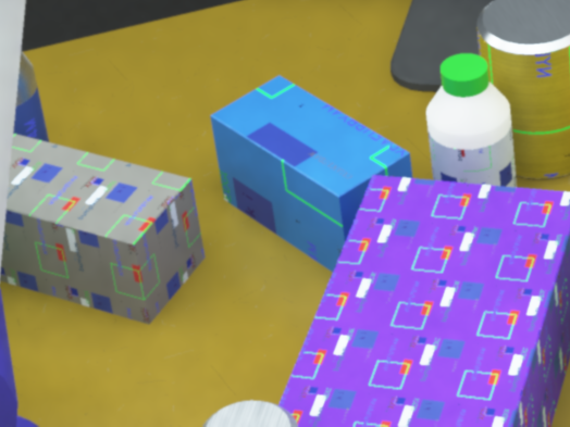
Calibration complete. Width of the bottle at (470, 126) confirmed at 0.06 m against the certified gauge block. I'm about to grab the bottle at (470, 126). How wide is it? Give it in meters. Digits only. 0.06
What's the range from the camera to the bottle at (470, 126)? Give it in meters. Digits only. 1.75
